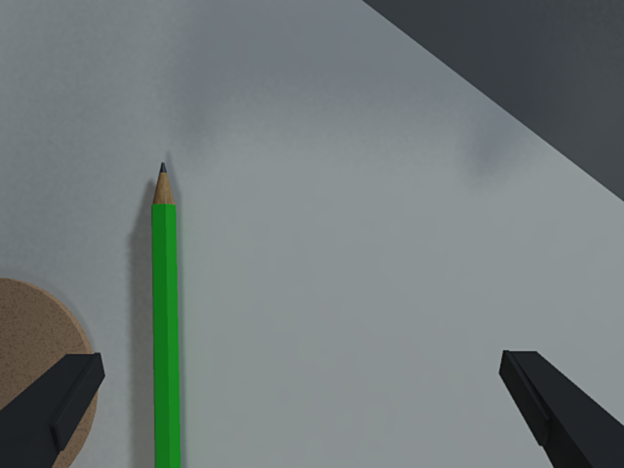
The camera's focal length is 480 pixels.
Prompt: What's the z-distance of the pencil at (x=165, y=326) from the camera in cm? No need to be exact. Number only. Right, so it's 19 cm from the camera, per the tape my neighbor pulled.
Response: 19

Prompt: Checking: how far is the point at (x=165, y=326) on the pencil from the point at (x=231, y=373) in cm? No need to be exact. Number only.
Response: 3

